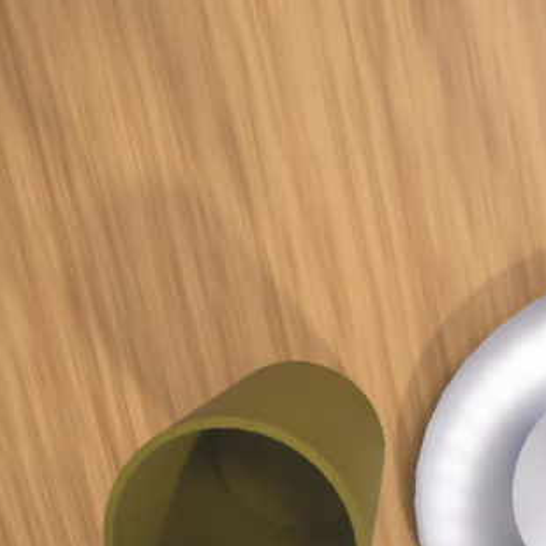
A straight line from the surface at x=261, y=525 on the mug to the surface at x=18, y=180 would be 18.8 cm long.
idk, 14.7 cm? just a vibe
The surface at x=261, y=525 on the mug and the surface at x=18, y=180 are 18.8 cm apart.
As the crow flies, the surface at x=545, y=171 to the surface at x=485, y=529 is 14.6 cm.
